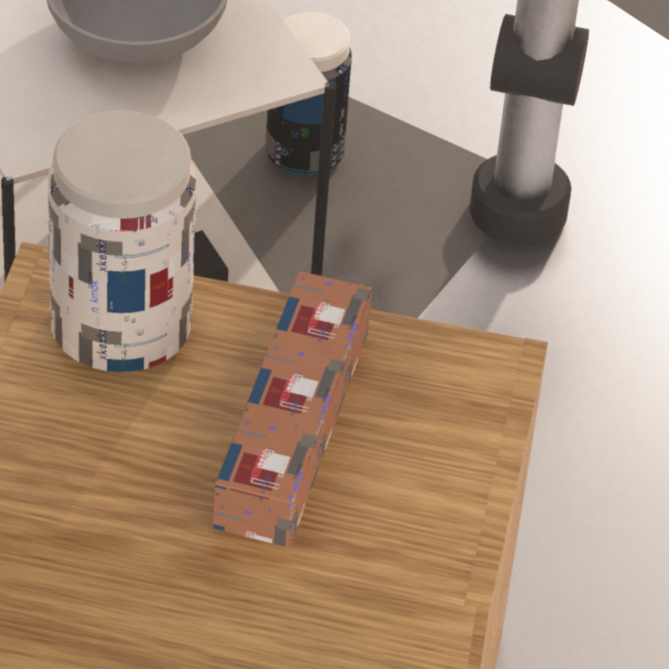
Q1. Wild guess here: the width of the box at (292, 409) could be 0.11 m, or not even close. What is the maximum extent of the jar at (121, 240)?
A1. around 0.16 m

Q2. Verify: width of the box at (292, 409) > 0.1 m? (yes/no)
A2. no

